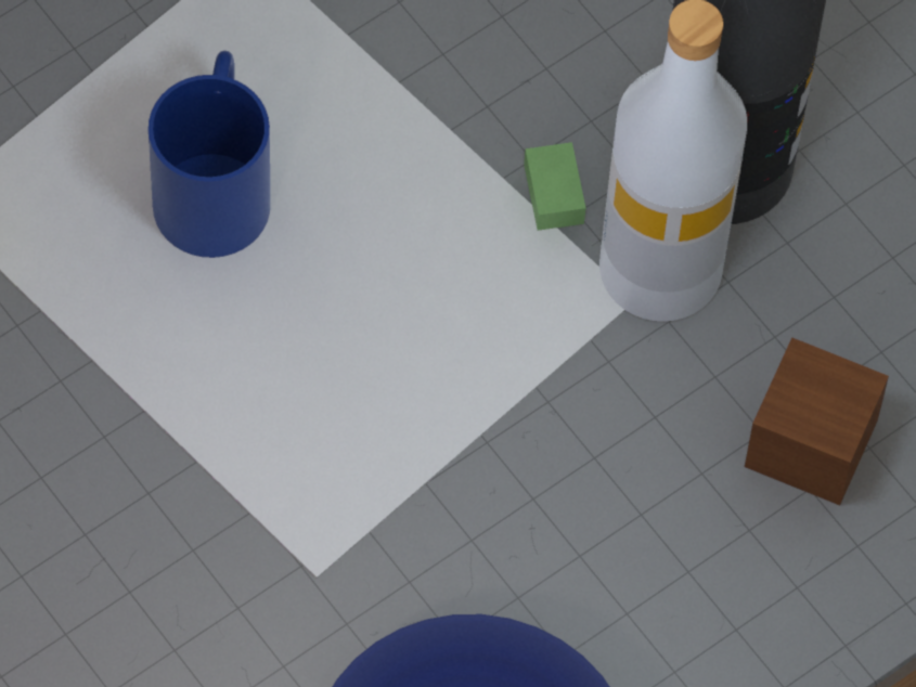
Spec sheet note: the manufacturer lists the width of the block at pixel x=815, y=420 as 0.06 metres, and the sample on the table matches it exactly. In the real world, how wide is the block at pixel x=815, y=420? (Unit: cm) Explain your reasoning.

Actual span ≈ 6.0 cm, as given
There's nothing to calculate: the width is 6.0 cm.
